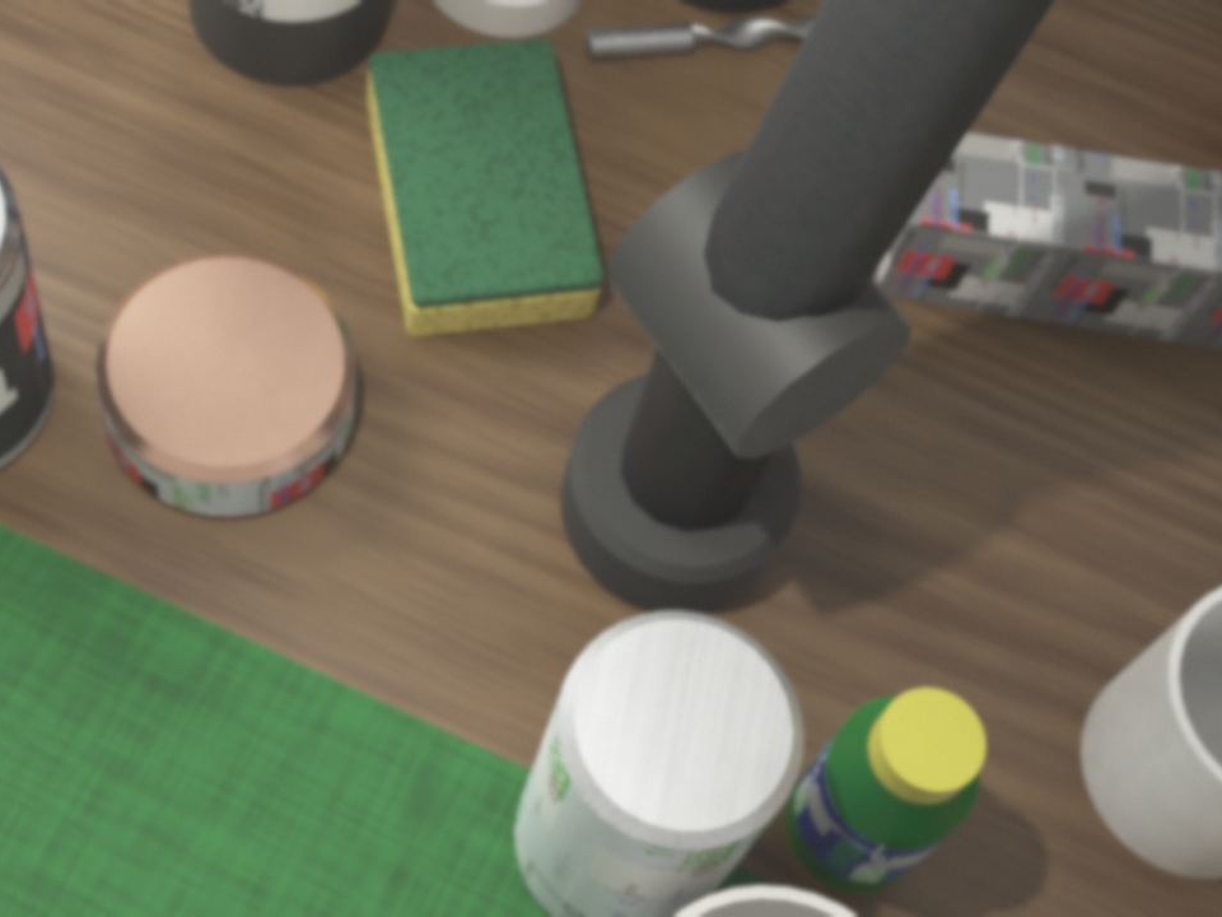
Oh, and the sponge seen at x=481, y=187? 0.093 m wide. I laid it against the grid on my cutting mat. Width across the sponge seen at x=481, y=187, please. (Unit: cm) Edge to edge, the sponge seen at x=481, y=187 spans 9.3 cm.
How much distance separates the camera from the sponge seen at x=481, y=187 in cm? The scene depth at the sponge seen at x=481, y=187 is 96 cm.
